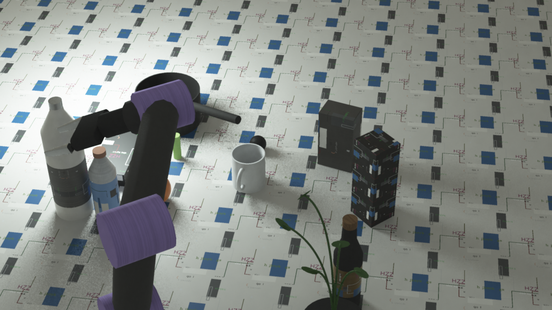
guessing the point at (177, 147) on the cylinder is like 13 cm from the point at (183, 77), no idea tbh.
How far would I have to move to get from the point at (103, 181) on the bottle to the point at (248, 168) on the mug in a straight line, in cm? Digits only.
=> 34
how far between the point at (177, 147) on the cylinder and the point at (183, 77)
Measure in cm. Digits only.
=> 25
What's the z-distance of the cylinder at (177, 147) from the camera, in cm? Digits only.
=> 236
